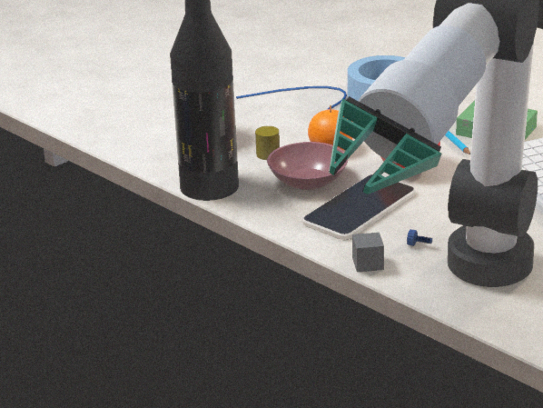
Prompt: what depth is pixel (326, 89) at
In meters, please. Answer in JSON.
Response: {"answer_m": 2.07}

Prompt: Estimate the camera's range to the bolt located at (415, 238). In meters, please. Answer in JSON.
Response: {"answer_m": 1.66}

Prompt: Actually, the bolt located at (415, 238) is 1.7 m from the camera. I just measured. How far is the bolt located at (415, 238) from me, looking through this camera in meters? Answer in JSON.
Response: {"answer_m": 1.7}

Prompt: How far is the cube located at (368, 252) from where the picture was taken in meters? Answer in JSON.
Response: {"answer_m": 1.65}

